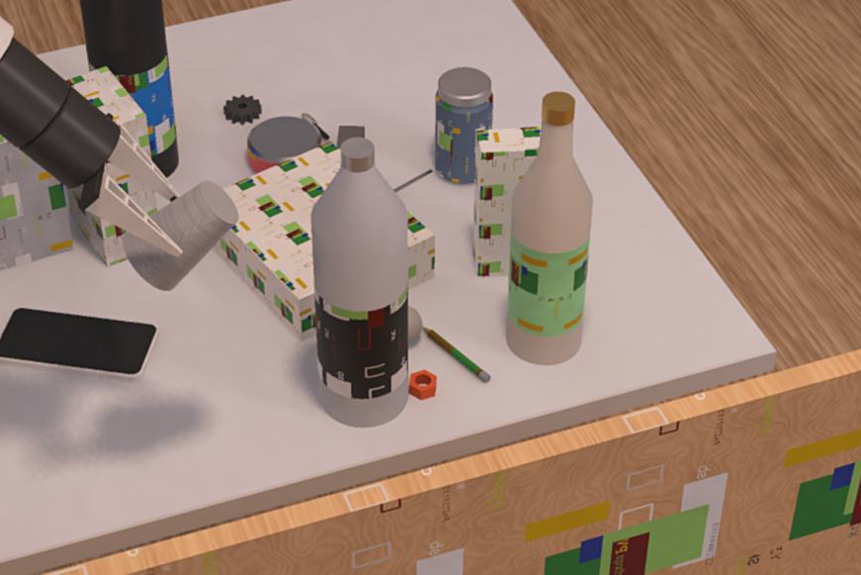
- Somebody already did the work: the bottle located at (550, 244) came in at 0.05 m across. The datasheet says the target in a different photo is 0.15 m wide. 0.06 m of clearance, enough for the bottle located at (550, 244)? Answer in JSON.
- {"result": true}
